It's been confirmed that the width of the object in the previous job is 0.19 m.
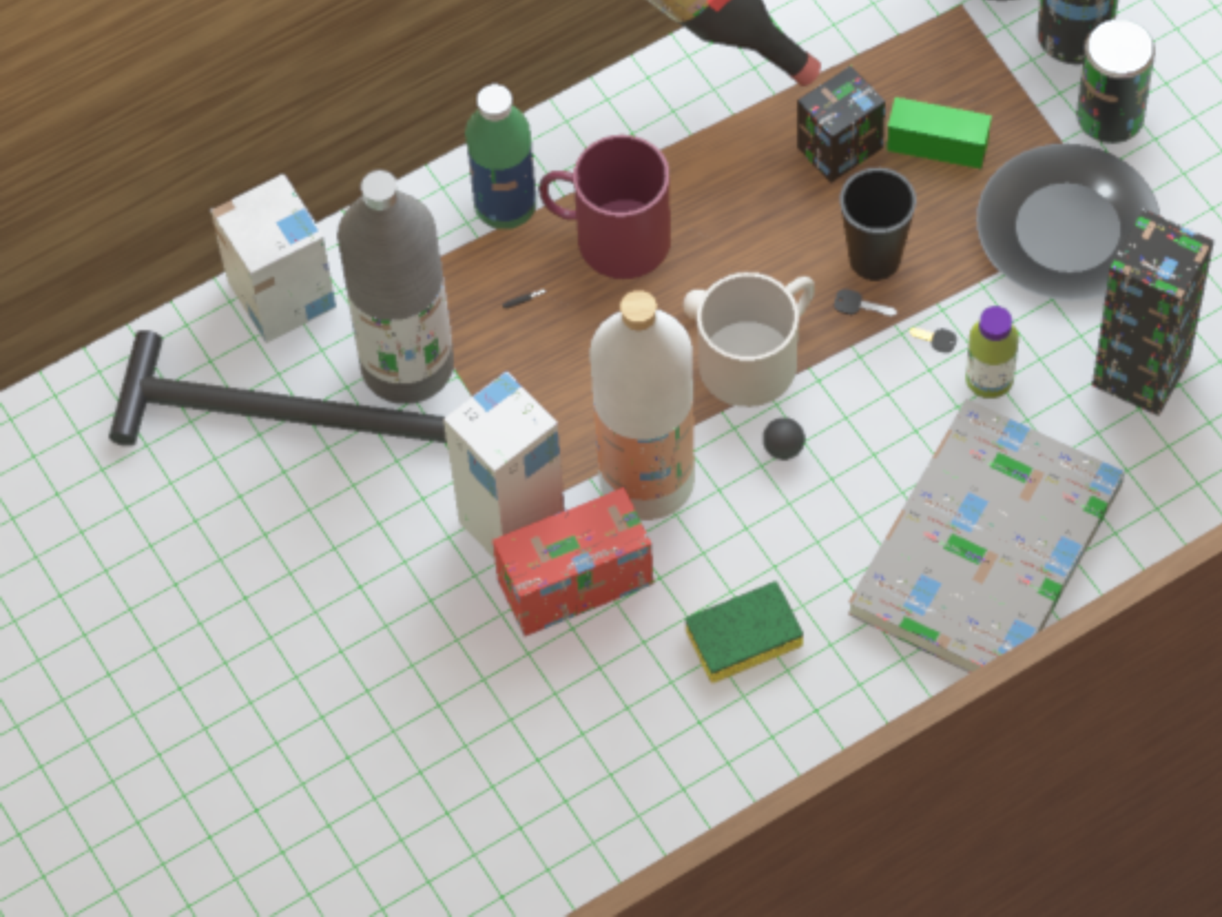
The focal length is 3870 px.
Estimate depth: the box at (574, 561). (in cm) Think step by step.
Real size ~ 13.5 cm
Edges: (504, 590), (645, 532)
Size in the image = sqrt((645 - 504)**2 + (590 - 532)**2) = 152 px
Distance from the camera = focal length * real size / size in the image = 3870 * 13.5 / 152 = 343.7 cm
